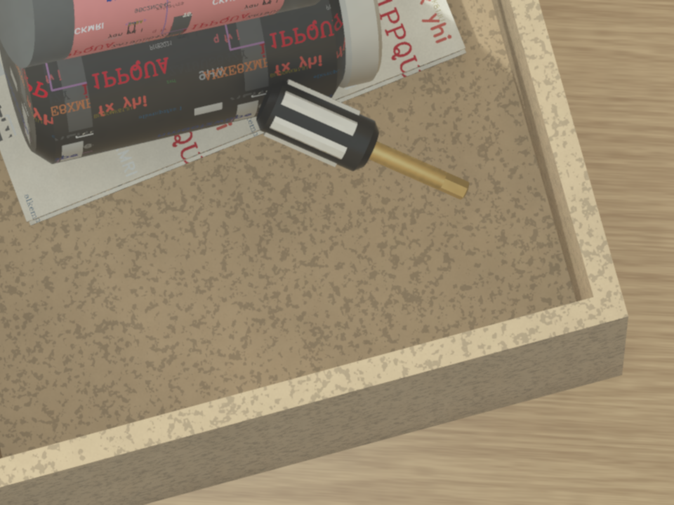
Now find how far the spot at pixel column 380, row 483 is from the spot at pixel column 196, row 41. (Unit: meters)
My estimate is 0.199 m.
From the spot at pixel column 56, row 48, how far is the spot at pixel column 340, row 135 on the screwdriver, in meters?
They're about 0.129 m apart.
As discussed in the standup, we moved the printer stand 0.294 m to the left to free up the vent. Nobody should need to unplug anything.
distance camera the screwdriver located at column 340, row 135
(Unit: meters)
Close to 1.178 m.
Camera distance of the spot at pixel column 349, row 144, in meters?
I'd estimate 1.179 m.
